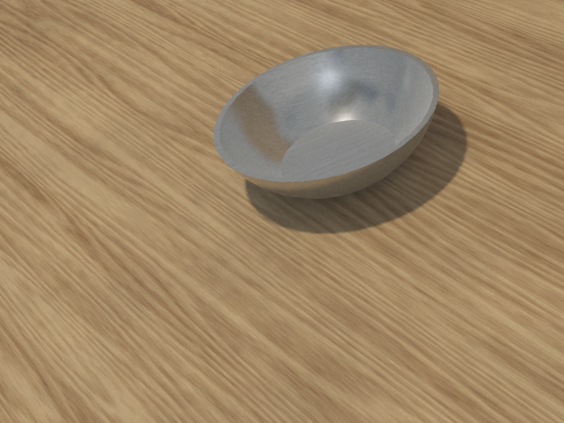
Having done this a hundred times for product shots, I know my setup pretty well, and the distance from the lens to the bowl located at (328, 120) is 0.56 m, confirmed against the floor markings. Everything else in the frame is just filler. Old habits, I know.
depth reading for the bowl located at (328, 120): 0.56 m
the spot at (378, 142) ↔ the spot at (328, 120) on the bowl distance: 0.037 m
